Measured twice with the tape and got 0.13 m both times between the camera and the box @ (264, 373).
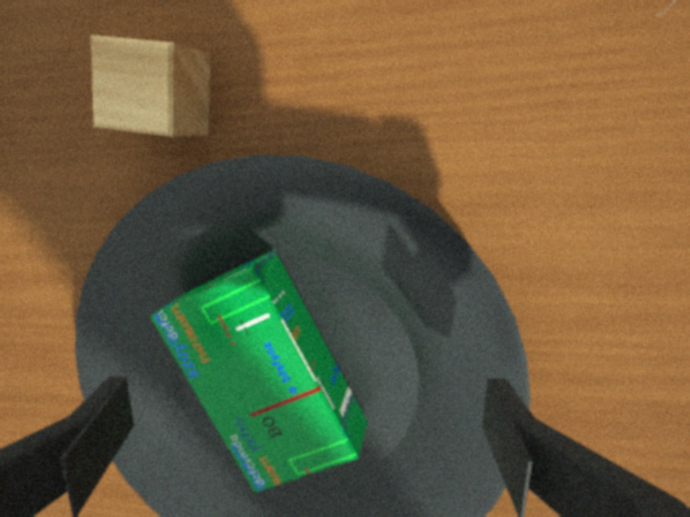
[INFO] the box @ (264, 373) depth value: 0.13 m
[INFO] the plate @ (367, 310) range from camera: 0.142 m
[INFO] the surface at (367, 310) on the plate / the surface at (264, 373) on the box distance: 0.033 m
